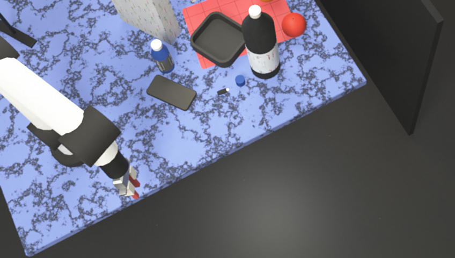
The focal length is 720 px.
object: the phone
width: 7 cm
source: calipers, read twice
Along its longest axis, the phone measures 15 cm.
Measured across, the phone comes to 7 cm.
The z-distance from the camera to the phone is 221 cm.
